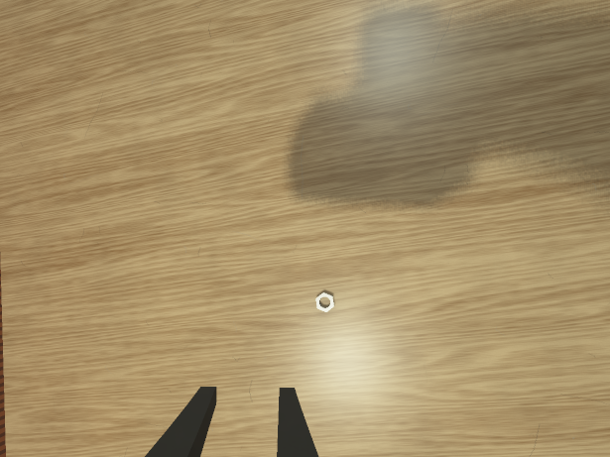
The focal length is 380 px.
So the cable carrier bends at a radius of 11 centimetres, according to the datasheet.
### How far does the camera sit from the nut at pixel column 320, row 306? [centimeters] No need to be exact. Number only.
36

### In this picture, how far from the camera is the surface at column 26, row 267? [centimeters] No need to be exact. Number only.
42

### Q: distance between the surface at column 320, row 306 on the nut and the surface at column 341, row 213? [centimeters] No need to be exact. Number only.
9

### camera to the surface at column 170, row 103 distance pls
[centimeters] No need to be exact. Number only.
41

